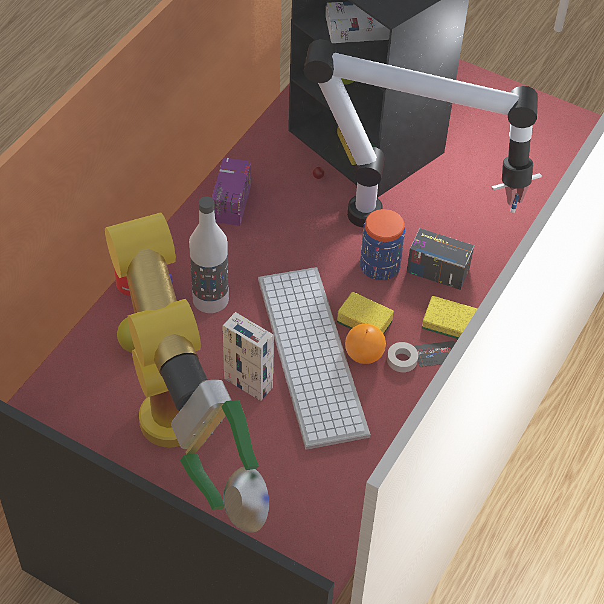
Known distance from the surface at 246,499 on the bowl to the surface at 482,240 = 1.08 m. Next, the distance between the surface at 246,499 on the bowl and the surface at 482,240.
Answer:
1.08 m.
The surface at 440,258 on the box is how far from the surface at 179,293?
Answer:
0.55 m.
